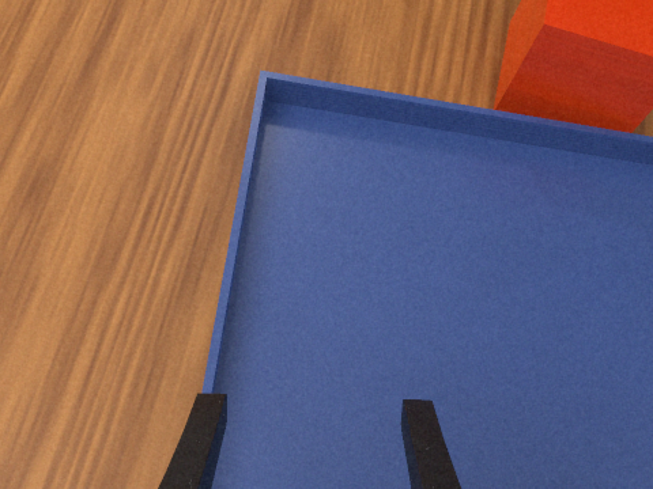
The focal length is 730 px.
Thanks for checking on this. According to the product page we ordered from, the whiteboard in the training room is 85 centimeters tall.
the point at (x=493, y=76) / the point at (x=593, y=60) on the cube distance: 5.5 centimeters
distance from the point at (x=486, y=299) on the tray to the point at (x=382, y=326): 4.1 centimeters
